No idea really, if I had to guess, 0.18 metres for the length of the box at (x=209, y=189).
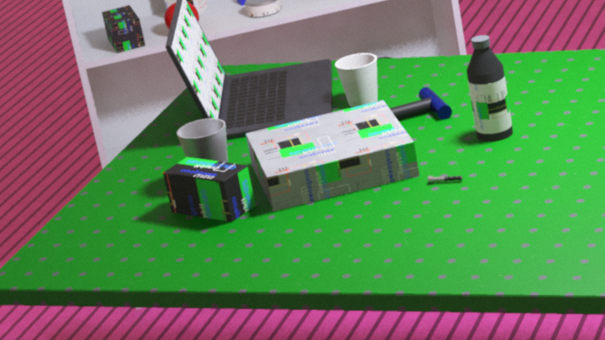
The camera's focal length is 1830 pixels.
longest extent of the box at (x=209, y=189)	0.15 metres
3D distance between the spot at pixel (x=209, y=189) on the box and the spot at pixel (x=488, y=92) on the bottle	0.5 metres
